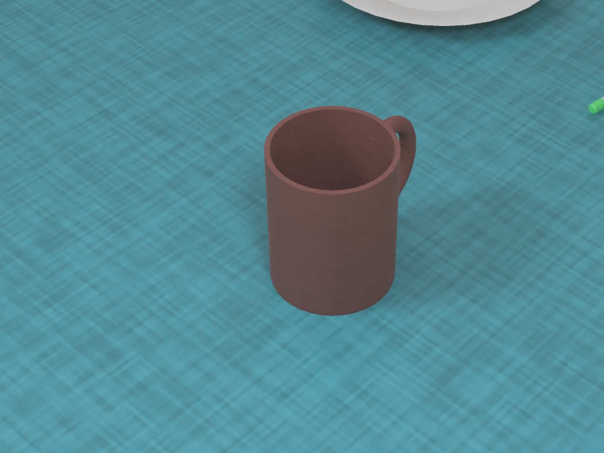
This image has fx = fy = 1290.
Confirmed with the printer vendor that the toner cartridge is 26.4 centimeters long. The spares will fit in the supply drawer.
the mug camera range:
68.6 centimeters.
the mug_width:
7.2 centimeters.
